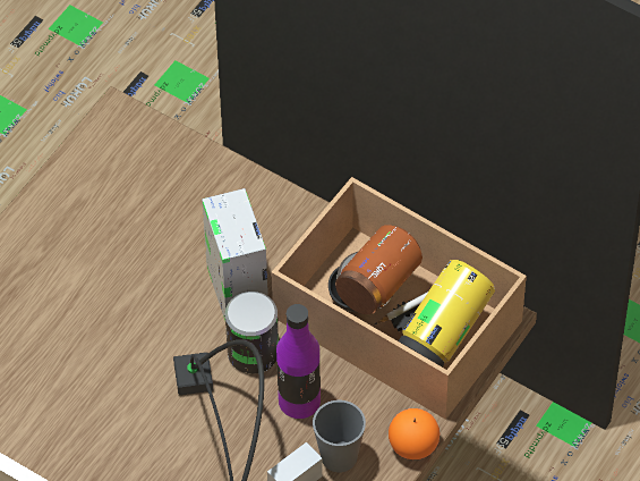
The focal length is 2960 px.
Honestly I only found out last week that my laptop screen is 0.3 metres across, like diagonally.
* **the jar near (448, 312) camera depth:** 4.1 metres.
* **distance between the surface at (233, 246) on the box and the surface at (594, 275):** 0.8 metres.
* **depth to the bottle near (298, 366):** 4.1 metres.
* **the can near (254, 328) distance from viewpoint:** 4.1 metres.
